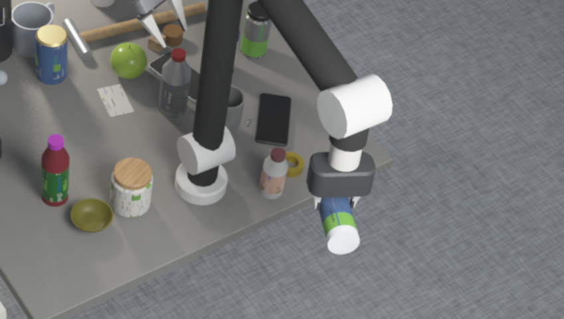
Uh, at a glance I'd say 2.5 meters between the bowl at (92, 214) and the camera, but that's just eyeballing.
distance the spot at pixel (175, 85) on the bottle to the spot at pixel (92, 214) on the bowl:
0.3 meters
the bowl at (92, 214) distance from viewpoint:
2.4 meters
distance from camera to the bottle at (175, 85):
2.6 meters
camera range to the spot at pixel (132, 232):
2.4 meters
